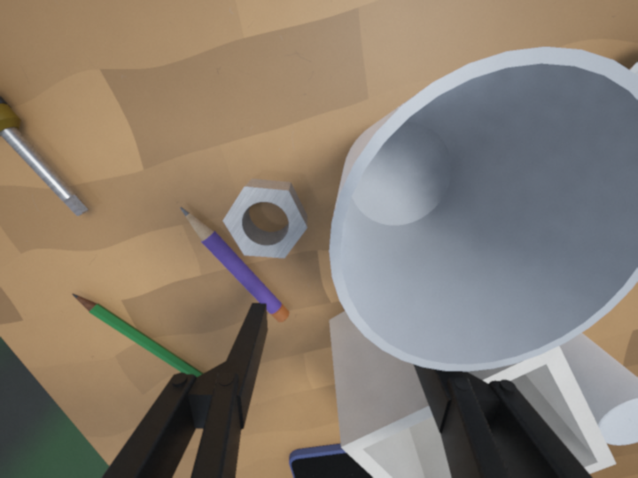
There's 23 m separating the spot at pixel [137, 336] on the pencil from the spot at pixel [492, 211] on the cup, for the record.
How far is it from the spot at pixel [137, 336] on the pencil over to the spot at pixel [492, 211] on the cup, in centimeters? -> It looks closer to 22.7 centimeters, so I'd double-check that 23 m.
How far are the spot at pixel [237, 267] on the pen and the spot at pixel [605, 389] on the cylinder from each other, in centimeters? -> About 21 centimeters.
